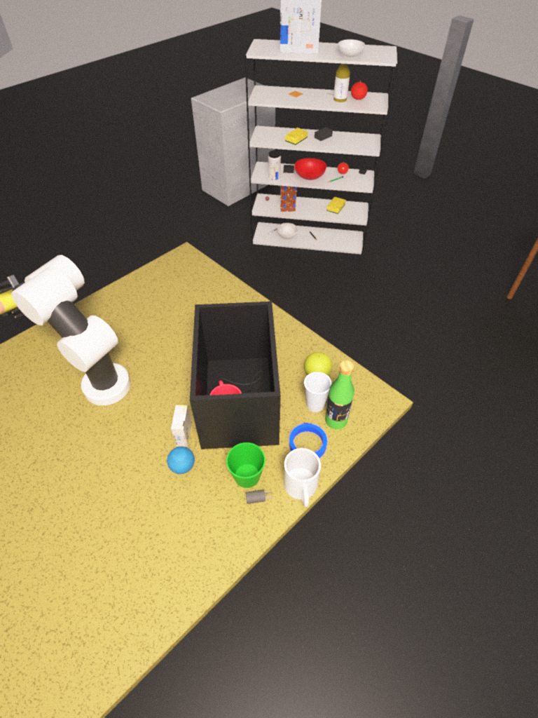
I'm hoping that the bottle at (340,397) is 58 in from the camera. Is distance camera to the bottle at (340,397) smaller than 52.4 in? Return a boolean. True
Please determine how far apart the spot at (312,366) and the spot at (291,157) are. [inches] 105.7 in.
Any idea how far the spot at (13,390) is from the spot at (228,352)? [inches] 24 in.
